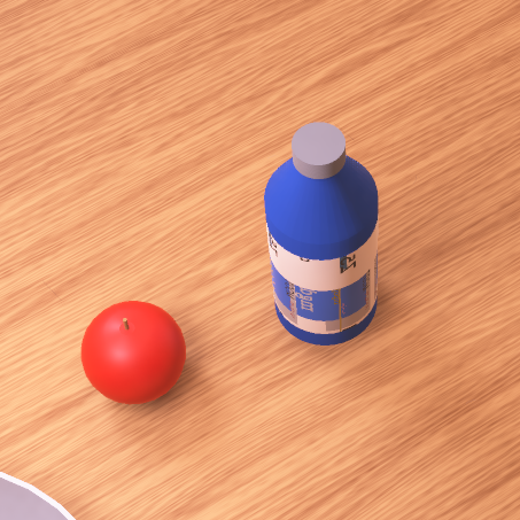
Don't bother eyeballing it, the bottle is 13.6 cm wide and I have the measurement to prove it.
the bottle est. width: 13.6 cm
